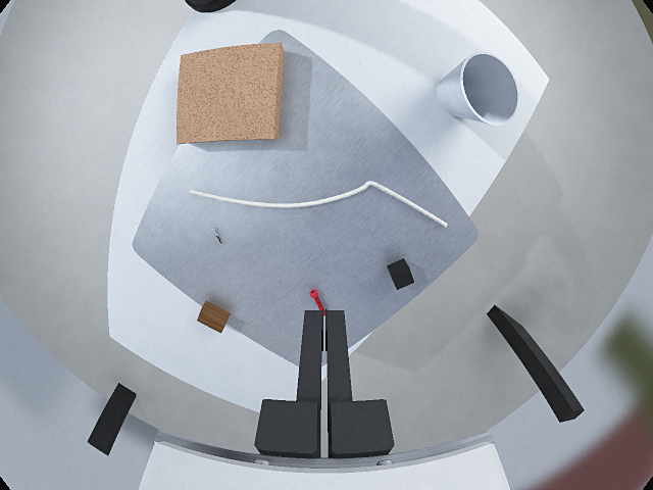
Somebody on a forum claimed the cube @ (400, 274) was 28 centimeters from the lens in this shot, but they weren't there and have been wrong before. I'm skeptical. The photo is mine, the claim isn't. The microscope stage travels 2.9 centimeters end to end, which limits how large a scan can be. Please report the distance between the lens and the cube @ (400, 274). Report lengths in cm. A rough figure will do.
34 centimeters
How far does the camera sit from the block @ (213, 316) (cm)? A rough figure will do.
38 centimeters
